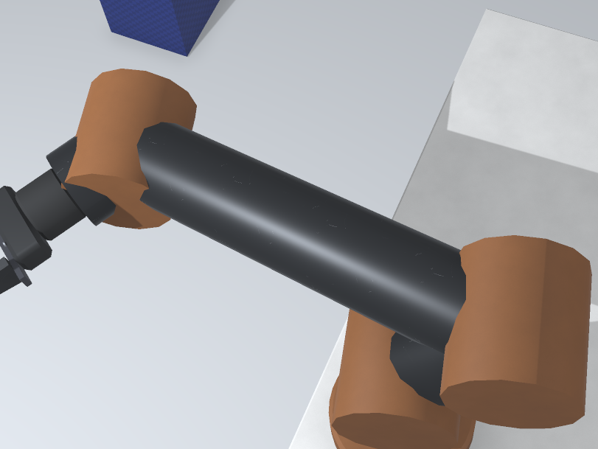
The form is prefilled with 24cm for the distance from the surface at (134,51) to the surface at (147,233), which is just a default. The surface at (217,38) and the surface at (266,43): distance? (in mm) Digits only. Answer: 99
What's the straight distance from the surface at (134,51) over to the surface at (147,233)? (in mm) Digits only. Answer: 403
